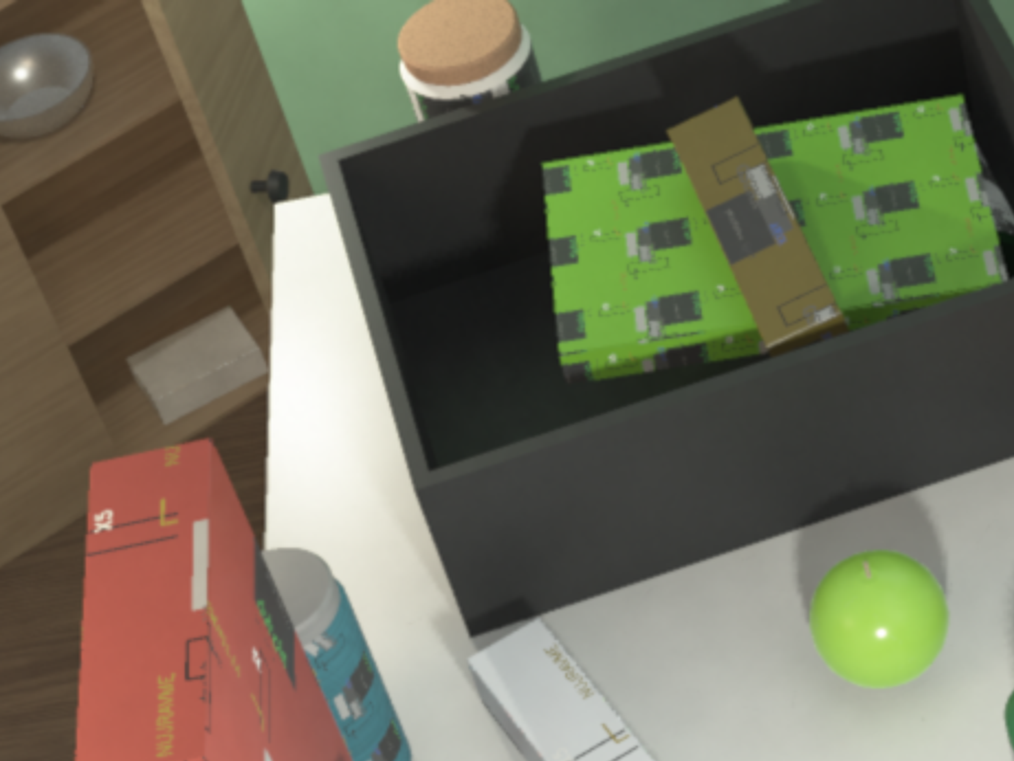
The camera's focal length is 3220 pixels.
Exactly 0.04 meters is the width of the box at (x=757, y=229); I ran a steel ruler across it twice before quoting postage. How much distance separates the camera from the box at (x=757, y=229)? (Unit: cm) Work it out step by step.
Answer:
True span ≈ 4.0 cm, as given
Opposite edges: (722, 248), (793, 214)
Span in pixels = √((793 - 722)² + (248 - 214)²) = 79 px
Depth = focal length · true span / span in pixels = 3220 · 4.0 / 79 = 163.0 cm
